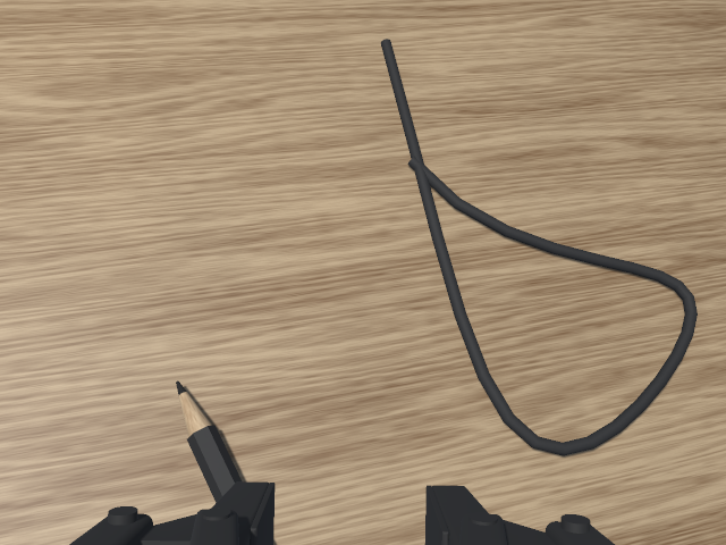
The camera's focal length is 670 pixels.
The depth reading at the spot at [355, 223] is 0.28 meters.
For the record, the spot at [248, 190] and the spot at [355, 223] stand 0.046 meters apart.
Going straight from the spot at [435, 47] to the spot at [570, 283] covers 0.132 meters.
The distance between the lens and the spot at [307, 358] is 0.252 meters.
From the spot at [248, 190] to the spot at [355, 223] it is 0.046 meters.
